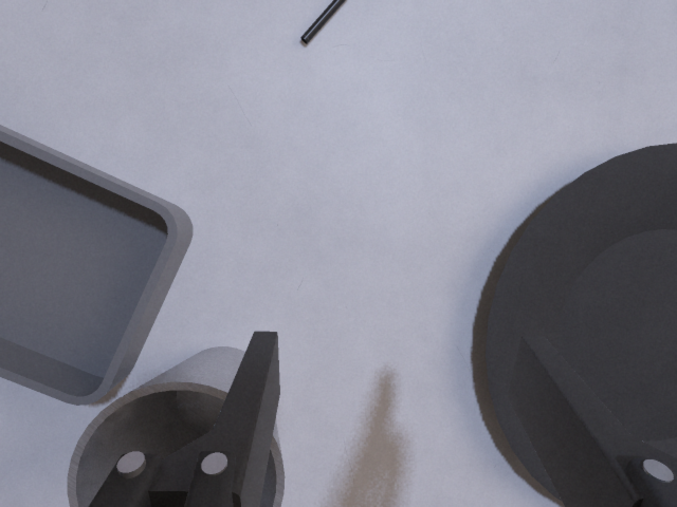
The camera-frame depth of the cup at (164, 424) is 20.7 centimeters.
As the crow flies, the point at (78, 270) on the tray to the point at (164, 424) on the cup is 9.1 centimeters.
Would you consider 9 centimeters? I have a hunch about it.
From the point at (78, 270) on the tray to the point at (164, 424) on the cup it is 9.1 centimeters.
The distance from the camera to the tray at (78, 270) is 21.4 centimeters.
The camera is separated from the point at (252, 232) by 22.3 centimeters.
